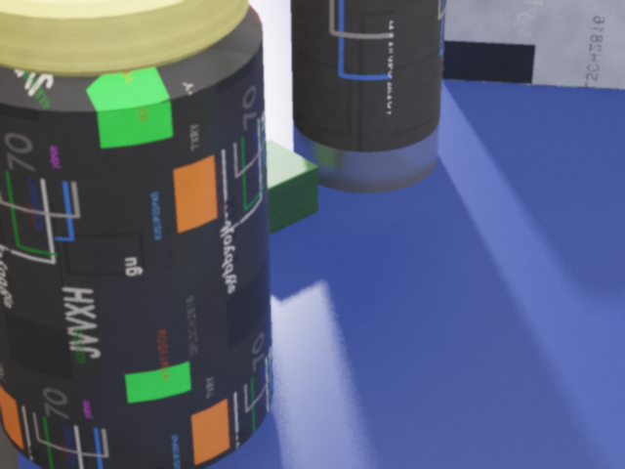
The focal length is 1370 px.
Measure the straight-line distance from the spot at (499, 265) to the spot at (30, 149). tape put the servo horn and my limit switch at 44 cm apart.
approx. 17.1 cm
